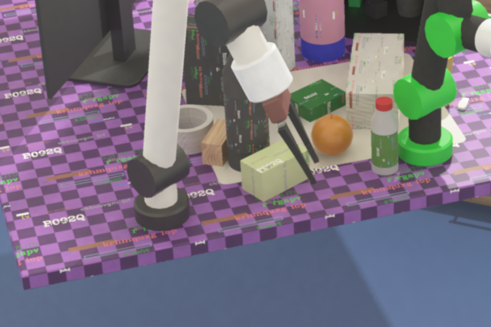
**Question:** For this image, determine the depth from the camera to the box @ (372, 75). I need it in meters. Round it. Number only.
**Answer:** 3.2

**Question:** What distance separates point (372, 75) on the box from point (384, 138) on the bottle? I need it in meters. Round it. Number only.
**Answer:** 0.2

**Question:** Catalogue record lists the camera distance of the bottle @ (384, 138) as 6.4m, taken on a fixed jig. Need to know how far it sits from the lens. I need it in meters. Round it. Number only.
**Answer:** 6.4

